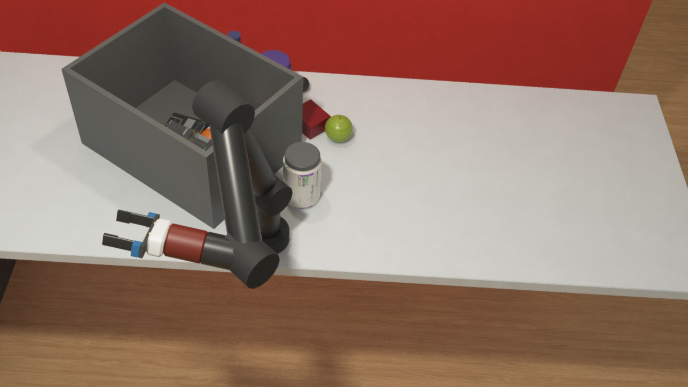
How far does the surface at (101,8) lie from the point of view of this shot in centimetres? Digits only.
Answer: 220
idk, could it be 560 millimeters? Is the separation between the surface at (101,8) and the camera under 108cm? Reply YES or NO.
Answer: NO.
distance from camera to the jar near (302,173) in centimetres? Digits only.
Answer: 162
